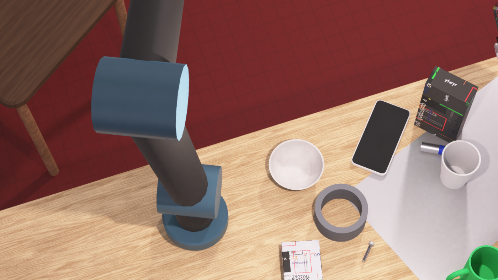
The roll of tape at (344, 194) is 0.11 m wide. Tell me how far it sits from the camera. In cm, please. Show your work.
Physical size = 11.0 cm (your figure)
Opposite edges: (315, 206), (366, 218)
Apparent size = sqrt((366 - 315)^2 + (218 - 206)^2) = 52 px
Focal length ≈ 1030 px
Distance = focal length * physical size / apparent size = 1030 * 11.0 / 52 = 217.9 cm
